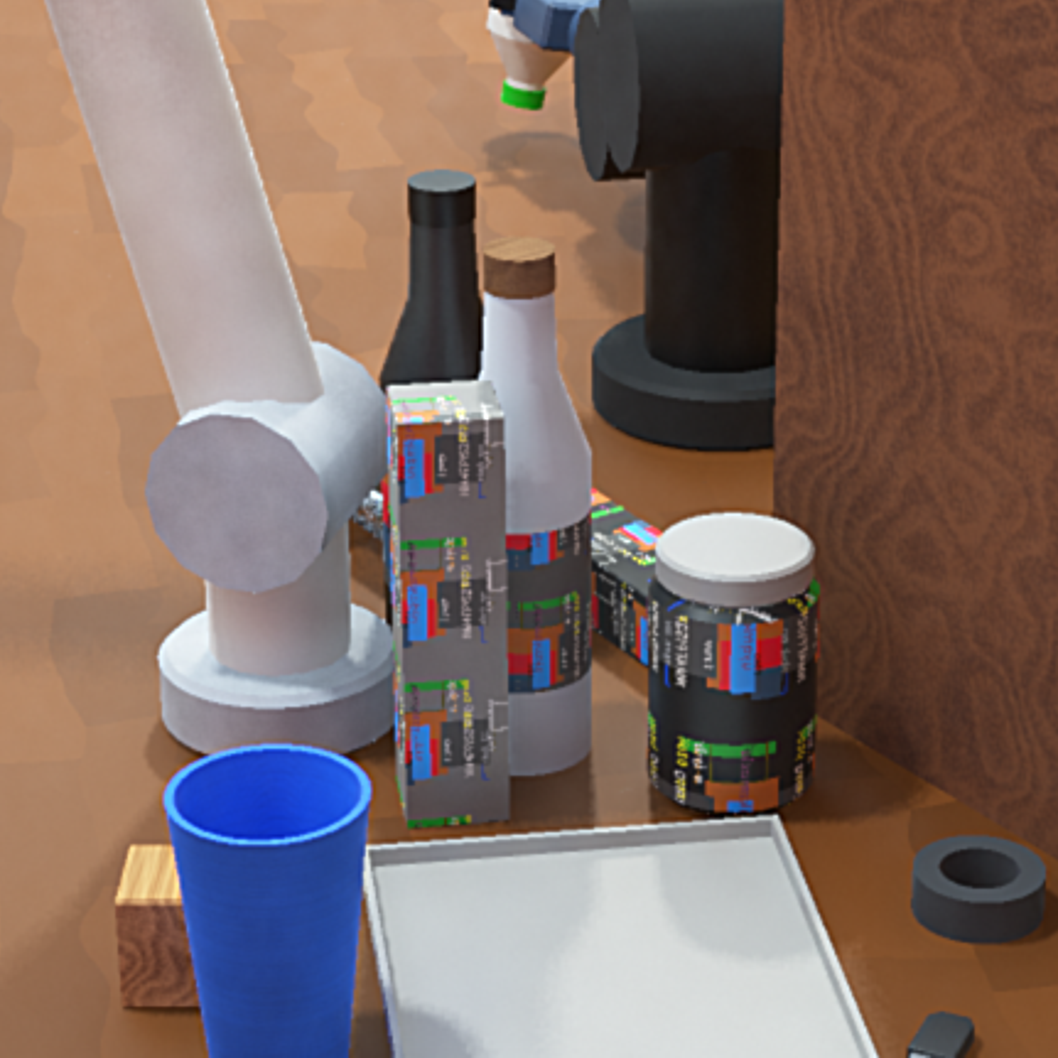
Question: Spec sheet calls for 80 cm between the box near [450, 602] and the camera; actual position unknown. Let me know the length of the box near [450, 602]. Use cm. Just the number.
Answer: 18.9

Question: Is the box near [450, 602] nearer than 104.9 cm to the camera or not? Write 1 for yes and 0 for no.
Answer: 0

